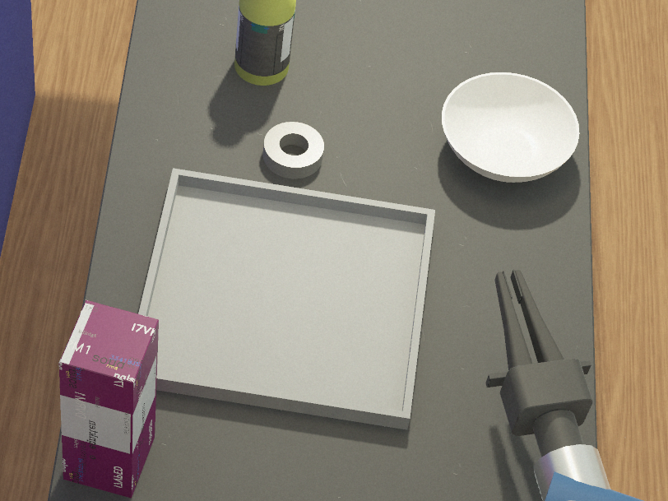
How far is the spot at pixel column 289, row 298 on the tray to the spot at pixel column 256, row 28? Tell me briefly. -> Just about 0.31 meters.
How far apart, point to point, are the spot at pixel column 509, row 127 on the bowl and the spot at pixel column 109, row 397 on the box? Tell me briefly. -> Roughly 0.66 meters.
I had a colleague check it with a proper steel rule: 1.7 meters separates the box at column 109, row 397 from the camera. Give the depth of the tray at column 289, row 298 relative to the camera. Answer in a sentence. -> The depth is 1.99 meters.
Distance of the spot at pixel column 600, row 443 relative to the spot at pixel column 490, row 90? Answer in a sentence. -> I get 0.87 meters.
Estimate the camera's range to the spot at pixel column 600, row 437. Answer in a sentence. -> The camera is 2.87 meters from the spot at pixel column 600, row 437.
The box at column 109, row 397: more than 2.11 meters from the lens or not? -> No.
